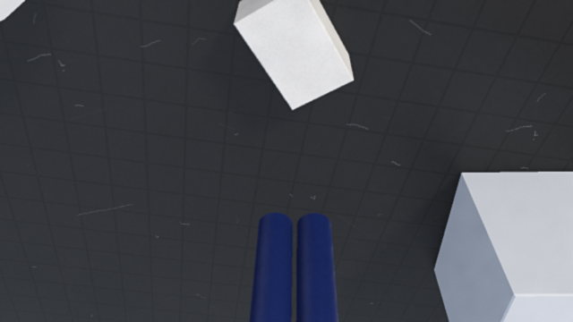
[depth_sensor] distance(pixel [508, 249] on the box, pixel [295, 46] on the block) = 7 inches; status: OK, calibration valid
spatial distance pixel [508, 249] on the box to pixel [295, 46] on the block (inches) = 7
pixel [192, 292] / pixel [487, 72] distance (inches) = 12.5
